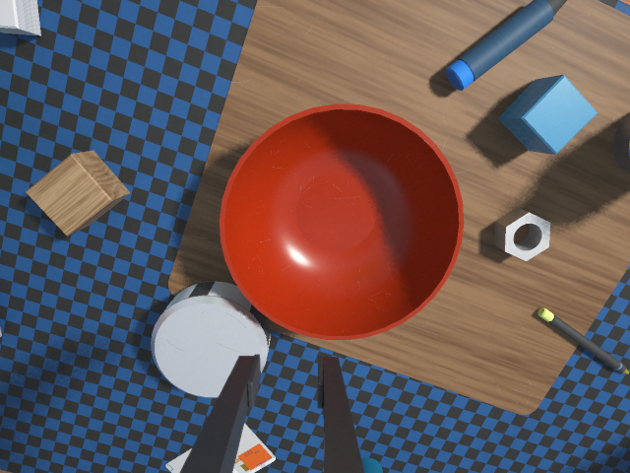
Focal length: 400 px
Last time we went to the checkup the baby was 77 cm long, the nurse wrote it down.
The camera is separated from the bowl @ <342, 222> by 29.7 cm.
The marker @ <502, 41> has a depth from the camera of 25.2 cm.
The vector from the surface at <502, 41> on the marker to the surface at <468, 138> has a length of 6.3 cm.
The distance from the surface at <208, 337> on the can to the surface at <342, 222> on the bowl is 12.7 cm.
